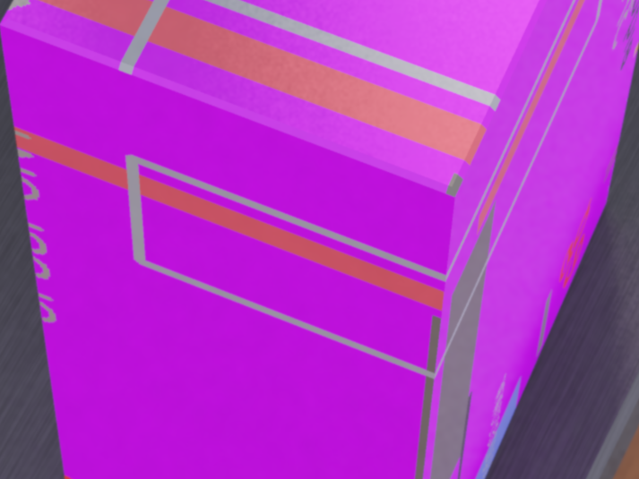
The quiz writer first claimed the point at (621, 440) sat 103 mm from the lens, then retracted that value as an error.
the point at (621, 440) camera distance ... 568 mm
